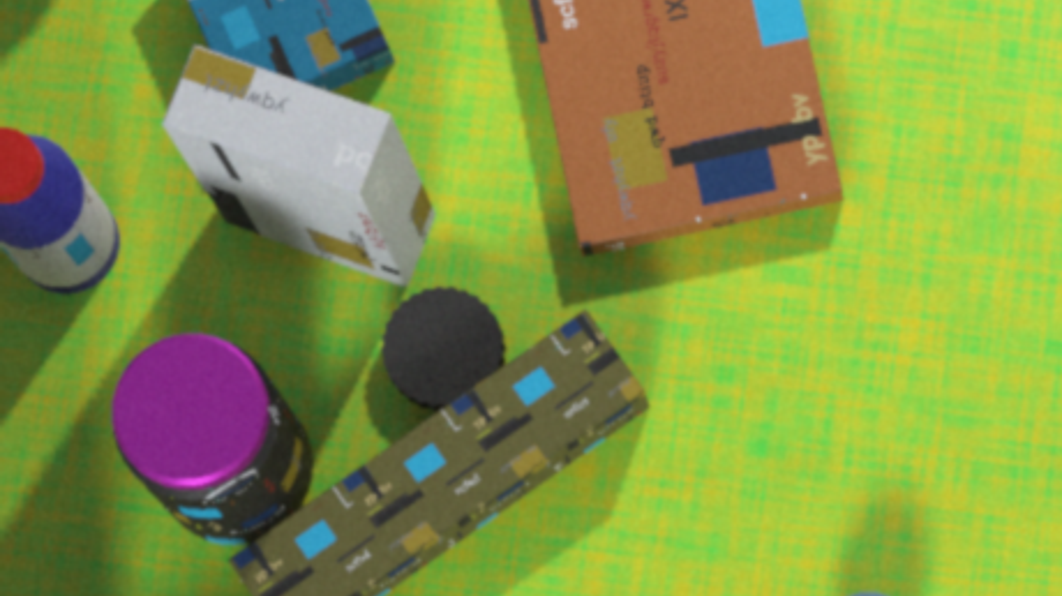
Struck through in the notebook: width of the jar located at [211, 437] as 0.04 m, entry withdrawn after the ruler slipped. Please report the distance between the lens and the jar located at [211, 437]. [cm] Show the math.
Physical size ≈ 6.9 cm
Endpoints: (143, 484), (276, 389)
Size in pixels = √((276 - 143)² + (484 - 389)²) = 163 px
Focal length ≈ 4590 px
Distance = focal length · physical size / size in pixels = 4590 · 6.9 / 163 = 194.3 cm
